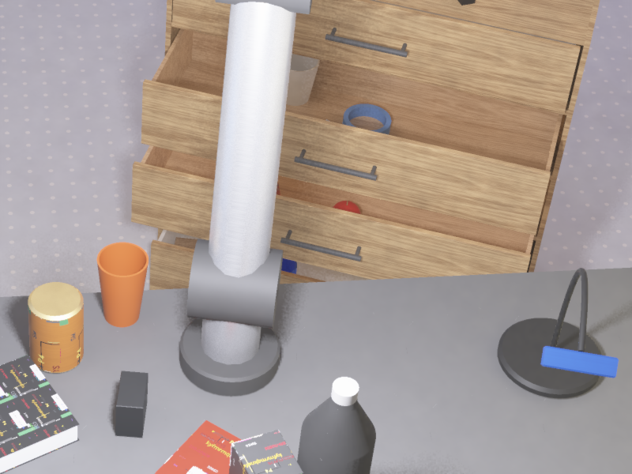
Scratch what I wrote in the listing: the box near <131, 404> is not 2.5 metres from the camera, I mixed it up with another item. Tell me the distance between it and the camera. 2.17 metres or so.
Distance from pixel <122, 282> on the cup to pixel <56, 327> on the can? The distance is about 0.12 metres.
